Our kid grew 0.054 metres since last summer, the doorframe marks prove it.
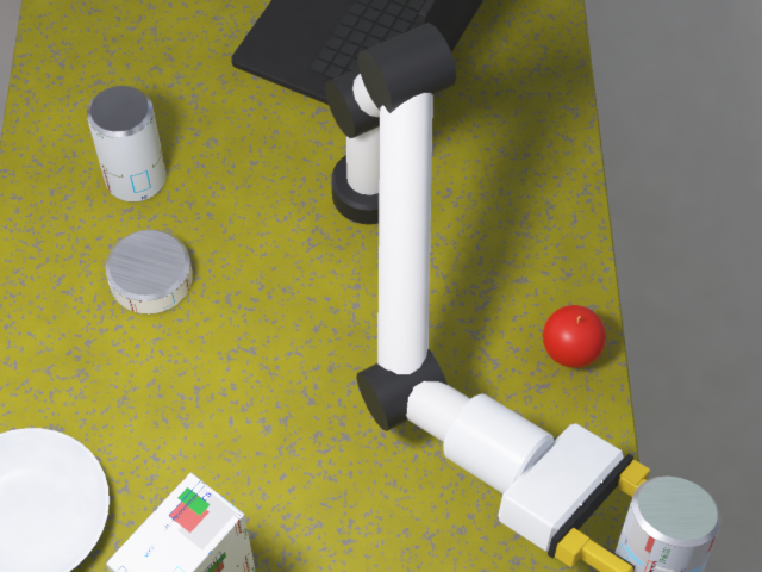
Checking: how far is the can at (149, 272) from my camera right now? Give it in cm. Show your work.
Physical size: about 8.4 cm
Edges: (108, 282), (190, 261)
Size in the image = sqrt((190 - 108)^2 + (282 - 261)^2) = 85 px
Focal length: about 1410 px
Distance from the camera = focal length * physical size / size in the image = 1410 * 8.4 / 85 = 139.3 cm
